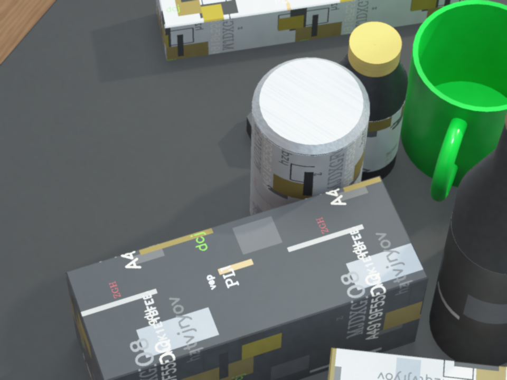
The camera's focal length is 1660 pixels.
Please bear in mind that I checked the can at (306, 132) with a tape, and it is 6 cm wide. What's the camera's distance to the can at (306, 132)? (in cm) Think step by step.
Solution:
Physical size = 6.0 cm (as stated)
Endpoints: (251, 135), (366, 138)
Apparent size = sqrt((366 - 251)**2 + (138 - 135)**2) = 115 px
Distance = focal length * physical size / apparent size = 1660 * 6.0 / 115 = 86.6 cm
